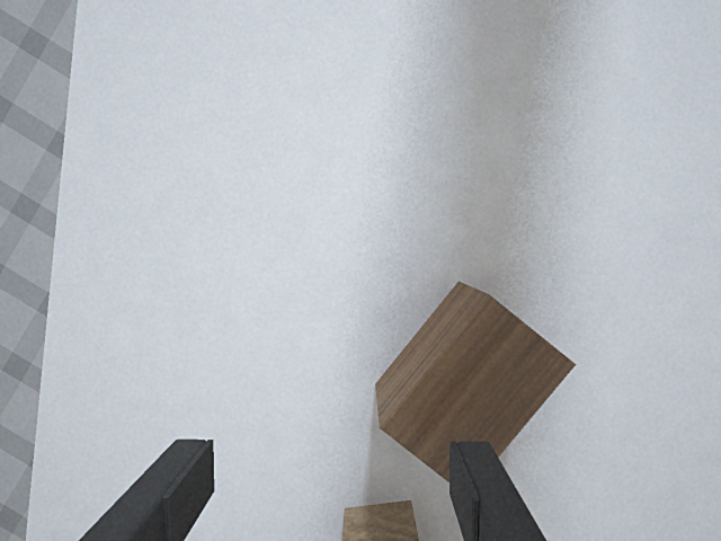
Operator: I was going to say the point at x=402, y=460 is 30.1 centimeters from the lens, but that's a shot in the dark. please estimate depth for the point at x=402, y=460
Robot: I'd estimate 20.1 centimeters.
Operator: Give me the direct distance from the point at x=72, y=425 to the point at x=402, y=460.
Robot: Straight line: 13.4 centimeters.
